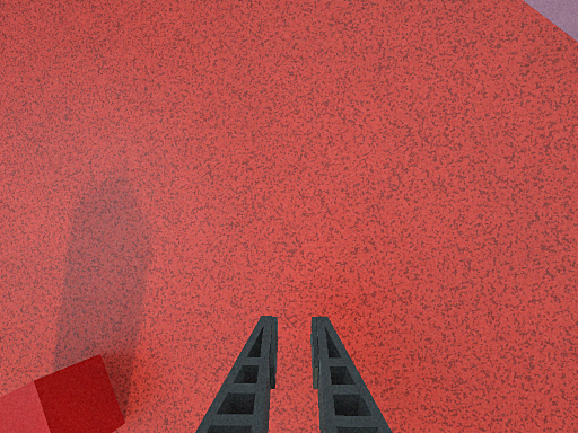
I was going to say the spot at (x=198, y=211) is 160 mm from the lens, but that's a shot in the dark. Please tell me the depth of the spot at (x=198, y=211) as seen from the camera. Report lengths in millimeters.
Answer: About 191 mm
